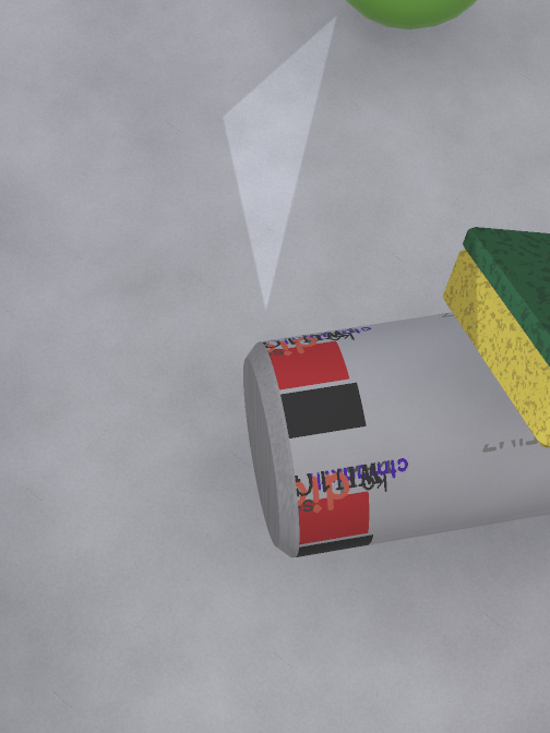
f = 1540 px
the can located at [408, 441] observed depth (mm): 439
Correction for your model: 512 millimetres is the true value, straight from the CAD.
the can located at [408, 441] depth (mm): 512
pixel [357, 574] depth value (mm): 566
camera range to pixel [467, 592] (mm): 564
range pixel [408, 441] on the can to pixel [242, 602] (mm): 95
